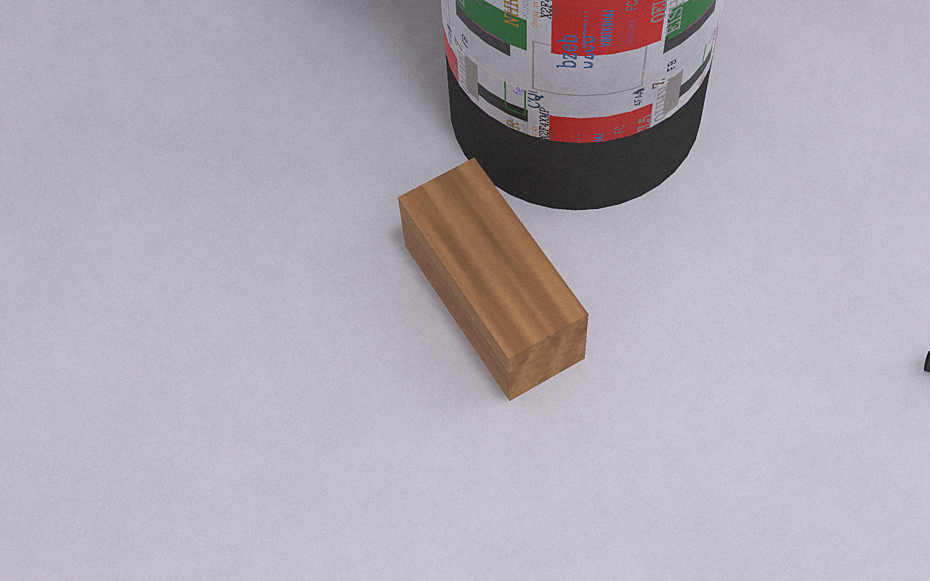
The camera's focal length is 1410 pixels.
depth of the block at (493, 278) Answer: 17 inches.
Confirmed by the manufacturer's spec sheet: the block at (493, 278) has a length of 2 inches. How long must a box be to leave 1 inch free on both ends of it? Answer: 4 inches.
